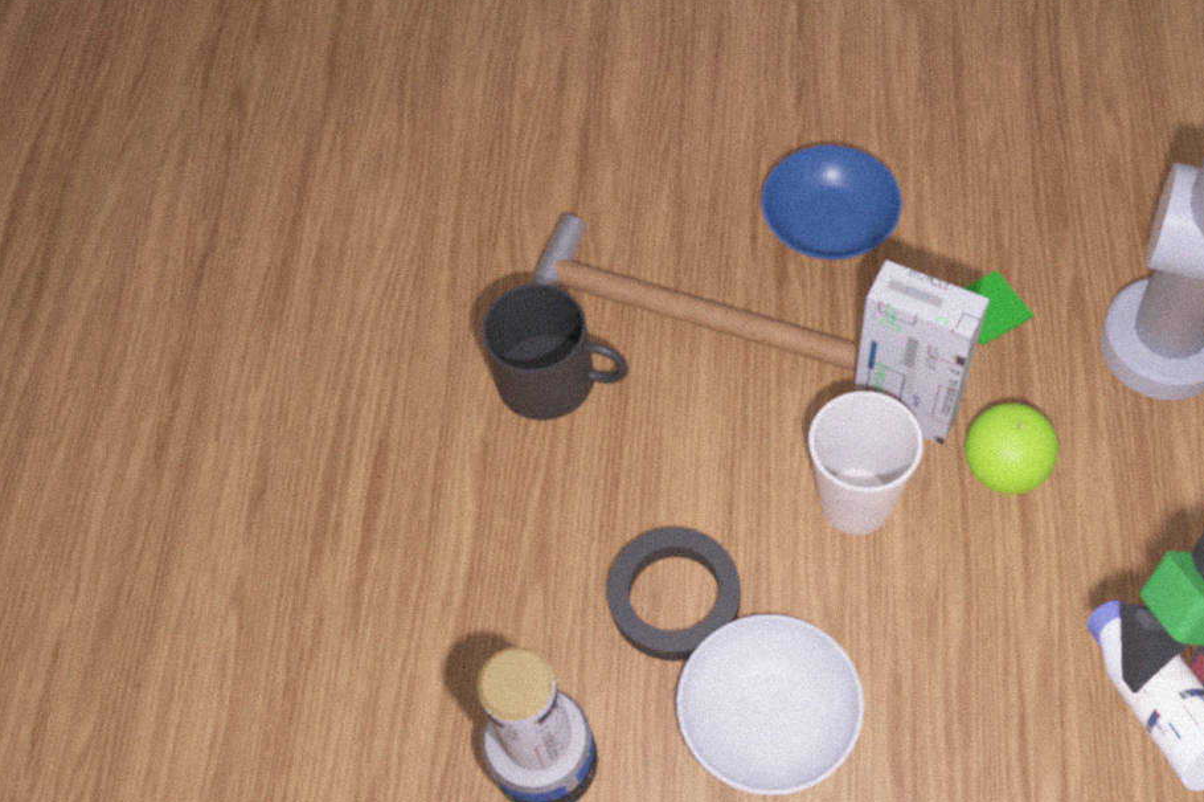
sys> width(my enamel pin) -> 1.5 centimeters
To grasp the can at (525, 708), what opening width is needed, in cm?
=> 5 centimeters
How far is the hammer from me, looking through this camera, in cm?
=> 139.4 centimeters
